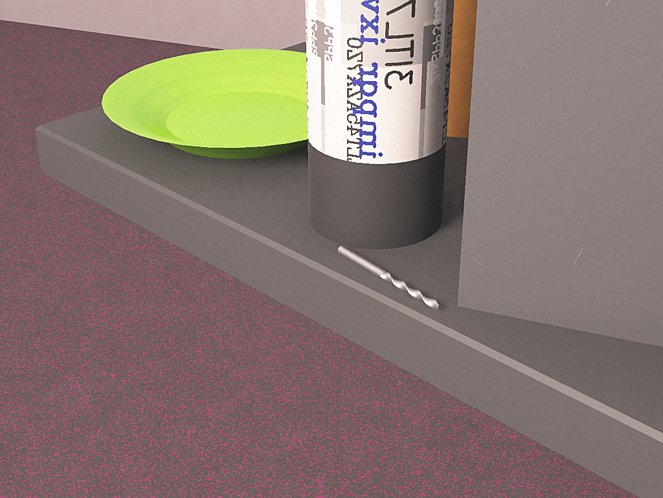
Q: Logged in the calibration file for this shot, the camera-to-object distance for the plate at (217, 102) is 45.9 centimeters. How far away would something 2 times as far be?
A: 91.8 centimeters
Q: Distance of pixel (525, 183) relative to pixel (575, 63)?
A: 3.7 centimeters
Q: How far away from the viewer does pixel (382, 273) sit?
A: 33.1 centimeters
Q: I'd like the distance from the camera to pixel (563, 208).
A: 28.9 centimeters
